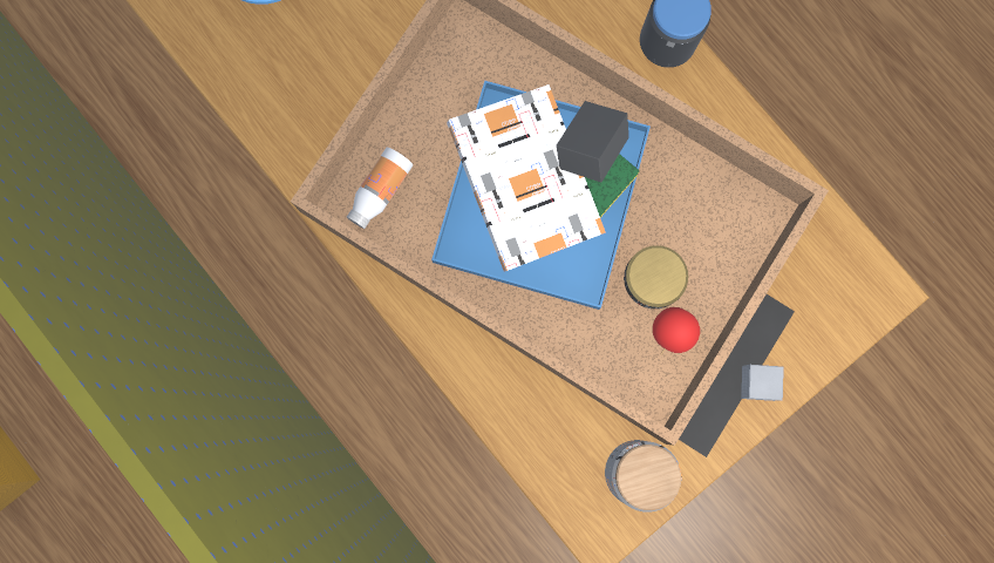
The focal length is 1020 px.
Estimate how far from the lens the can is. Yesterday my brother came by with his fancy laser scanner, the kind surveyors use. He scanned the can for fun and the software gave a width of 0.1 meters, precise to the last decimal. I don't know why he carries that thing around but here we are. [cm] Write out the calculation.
Physical span: about 10.0 cm (your figure)
Edges: (633, 299), (678, 255)
Span in the image = sqrt((678 - 633)^2 + (299 - 255)^2) = 63 px
Depth = focal length * physical span / span in the image = 1020 * 10.0 / 63 = 161.9 cm
